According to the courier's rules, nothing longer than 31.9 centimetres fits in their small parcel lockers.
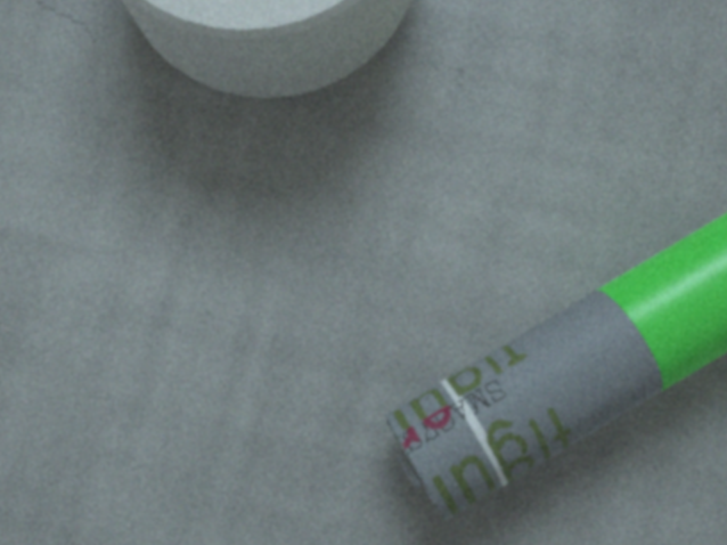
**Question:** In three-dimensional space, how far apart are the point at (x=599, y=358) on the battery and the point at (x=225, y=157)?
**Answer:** Around 7 centimetres.

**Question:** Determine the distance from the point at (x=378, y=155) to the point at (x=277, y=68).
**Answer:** About 2.4 centimetres.

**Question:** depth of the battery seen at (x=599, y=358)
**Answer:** Somewhere near 13.9 centimetres.

